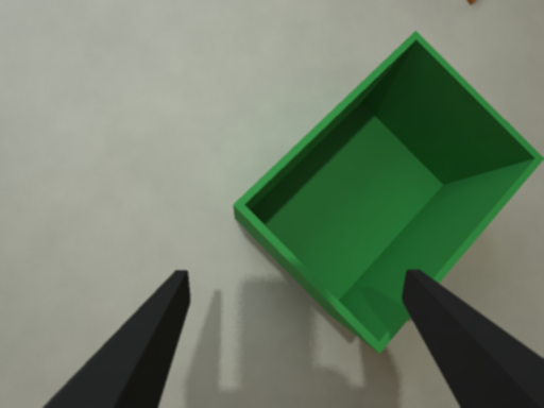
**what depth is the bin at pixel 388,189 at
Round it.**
0.2m.

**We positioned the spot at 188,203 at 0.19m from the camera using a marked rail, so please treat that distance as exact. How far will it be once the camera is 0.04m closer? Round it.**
0.15m.

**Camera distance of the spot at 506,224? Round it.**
0.21m.

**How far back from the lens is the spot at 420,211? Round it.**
0.2m.

